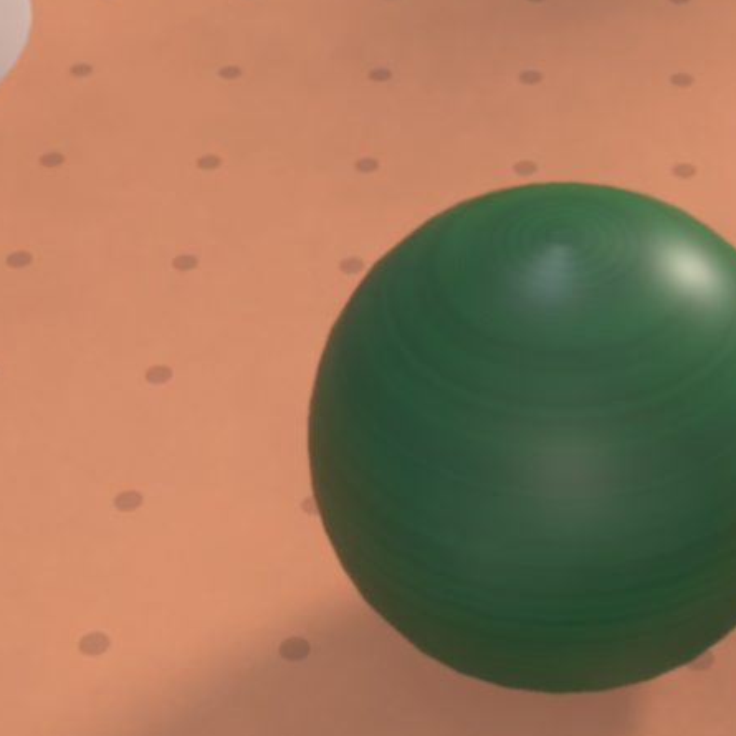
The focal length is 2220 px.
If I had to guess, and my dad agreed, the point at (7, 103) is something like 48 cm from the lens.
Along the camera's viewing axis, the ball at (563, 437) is 21.8 cm out.
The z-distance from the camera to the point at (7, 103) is 34.9 cm.
